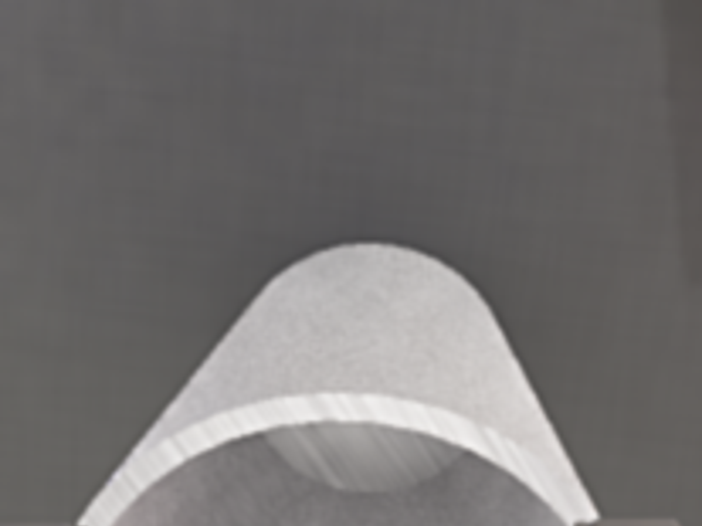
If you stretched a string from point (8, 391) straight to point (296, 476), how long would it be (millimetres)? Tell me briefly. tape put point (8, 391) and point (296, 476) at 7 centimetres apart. The vector from point (8, 391) to point (296, 476) has a length of 70 mm.
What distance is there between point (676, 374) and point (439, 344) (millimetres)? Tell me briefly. The straight-line distance between point (676, 374) and point (439, 344) is 105 mm.
